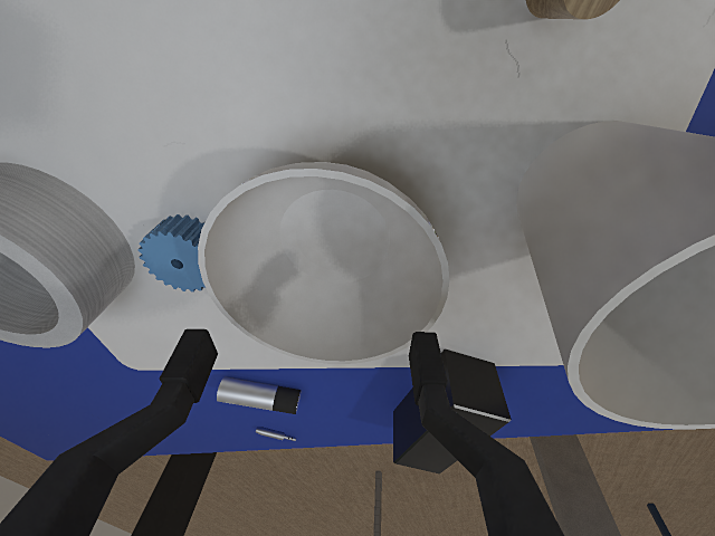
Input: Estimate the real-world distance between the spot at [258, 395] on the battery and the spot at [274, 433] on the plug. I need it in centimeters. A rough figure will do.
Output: 9
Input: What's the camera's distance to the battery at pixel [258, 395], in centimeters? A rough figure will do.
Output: 28
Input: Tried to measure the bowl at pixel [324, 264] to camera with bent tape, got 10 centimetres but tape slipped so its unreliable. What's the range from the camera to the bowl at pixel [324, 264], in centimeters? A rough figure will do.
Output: 20
